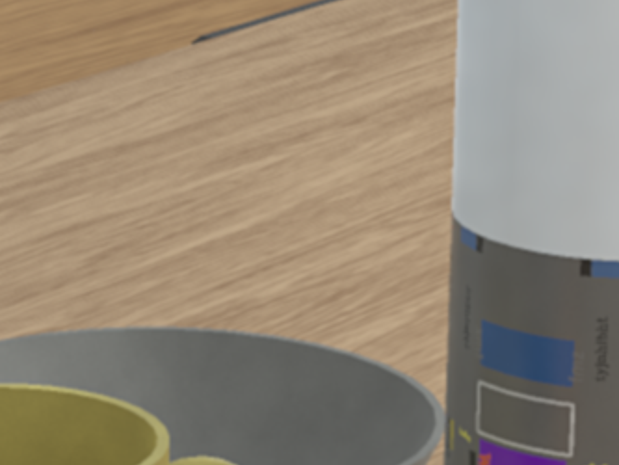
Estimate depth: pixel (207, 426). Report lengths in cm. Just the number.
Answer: 119
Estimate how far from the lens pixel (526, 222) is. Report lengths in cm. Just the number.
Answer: 90.4
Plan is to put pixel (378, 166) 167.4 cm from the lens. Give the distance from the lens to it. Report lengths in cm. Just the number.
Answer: 159.2
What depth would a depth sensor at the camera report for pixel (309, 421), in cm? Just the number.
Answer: 117.9
